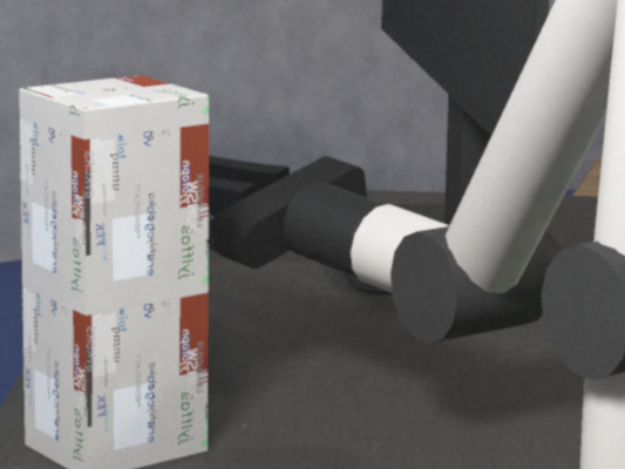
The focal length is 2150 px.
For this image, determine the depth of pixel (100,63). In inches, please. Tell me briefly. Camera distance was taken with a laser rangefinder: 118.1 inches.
118.1 inches, going by the figure you gave.

